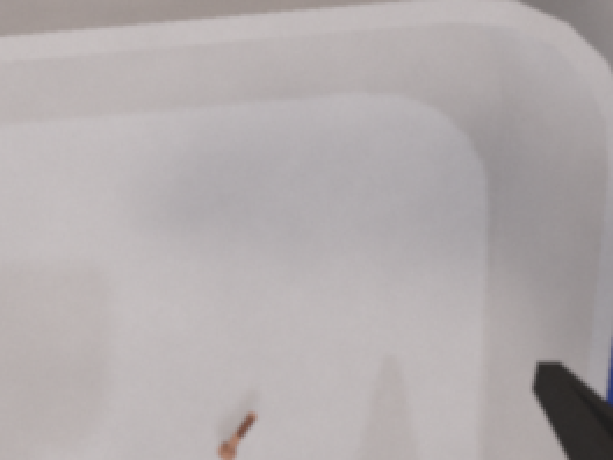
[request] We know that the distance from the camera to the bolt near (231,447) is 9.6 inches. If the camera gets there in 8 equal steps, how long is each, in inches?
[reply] 1.2 inches
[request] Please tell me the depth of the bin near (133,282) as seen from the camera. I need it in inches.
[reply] 8.7 inches
